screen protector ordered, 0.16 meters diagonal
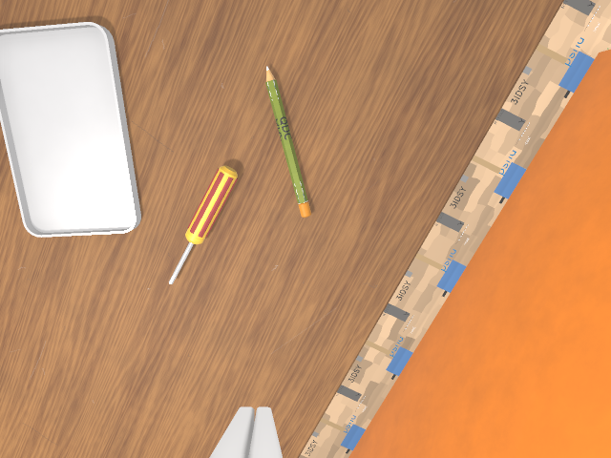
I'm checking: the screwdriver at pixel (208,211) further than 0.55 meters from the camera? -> No
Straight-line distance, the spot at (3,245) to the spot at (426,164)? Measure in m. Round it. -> Approx. 0.41 meters
